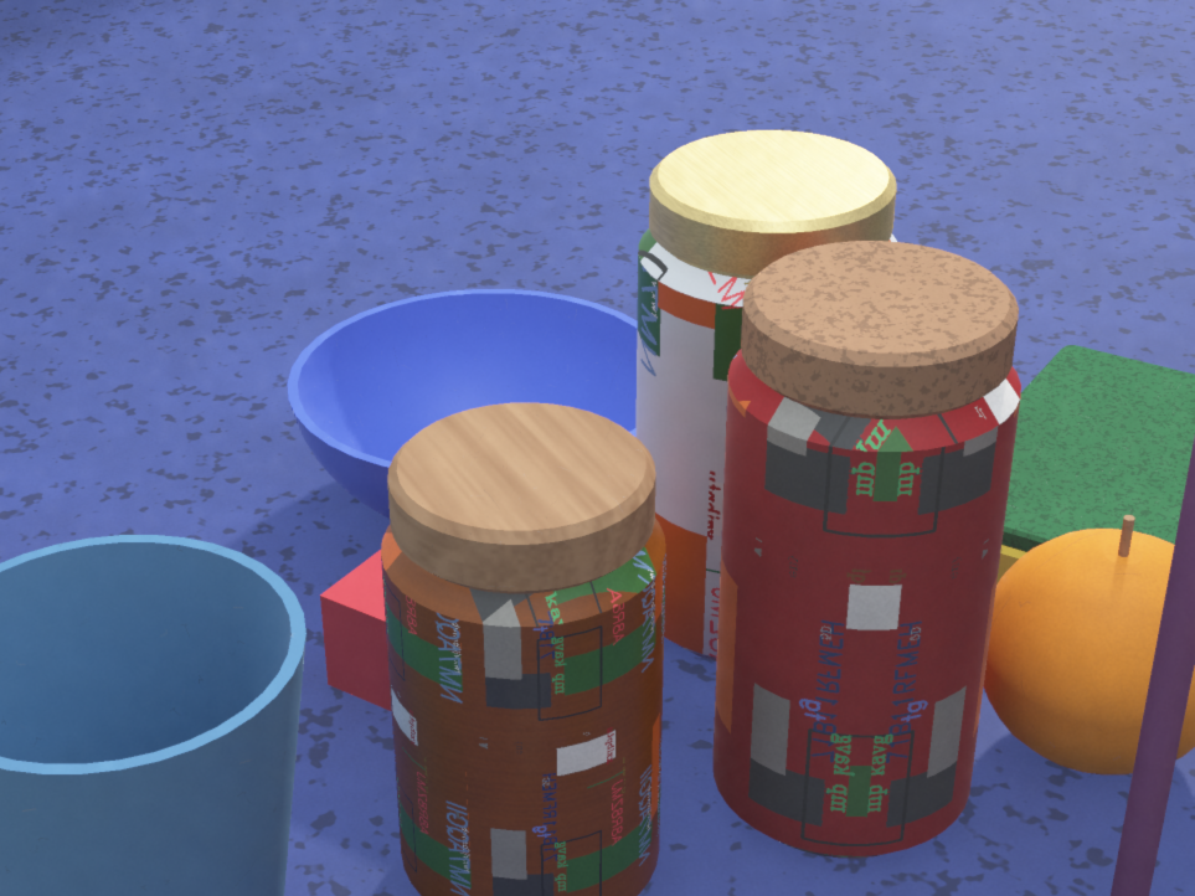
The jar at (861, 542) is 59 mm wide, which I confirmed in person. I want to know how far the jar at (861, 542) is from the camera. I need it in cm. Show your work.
True size ~ 5.9 cm (given)
Edges: (722, 531), (998, 566)
Size in the image = sqrt((998 - 722)**2 + (566 - 531)**2) = 278 px
Focal length ~ 2080 px
Depth = focal length * true size / size in the image = 2080 * 5.9 / 278 = 44.1 cm
